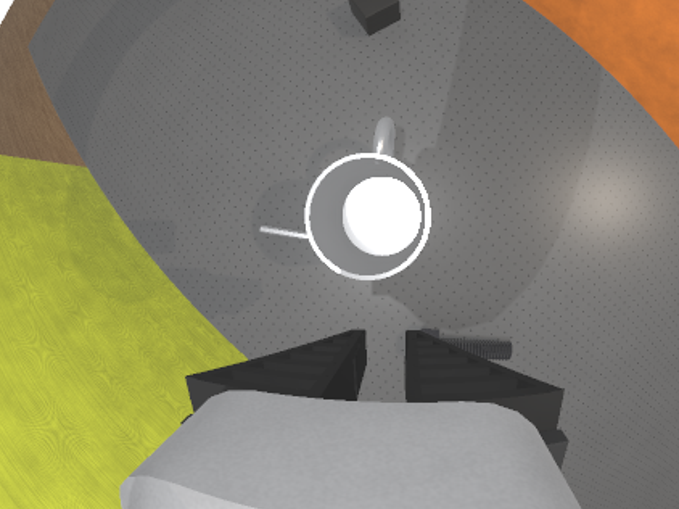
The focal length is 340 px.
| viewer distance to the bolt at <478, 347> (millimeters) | 293 |
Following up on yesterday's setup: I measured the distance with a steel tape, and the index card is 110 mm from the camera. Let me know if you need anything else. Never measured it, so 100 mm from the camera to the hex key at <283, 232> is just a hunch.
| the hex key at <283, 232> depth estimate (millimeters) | 334 |
